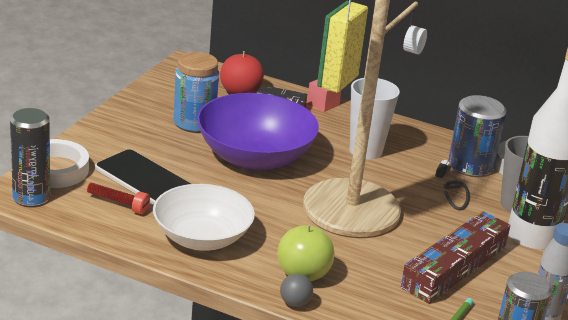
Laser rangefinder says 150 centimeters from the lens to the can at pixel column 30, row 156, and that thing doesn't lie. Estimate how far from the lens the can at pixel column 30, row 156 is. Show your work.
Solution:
Depth ≈ 150.0 cm, as given
There's nothing to calculate: the depth is 150.0 cm.
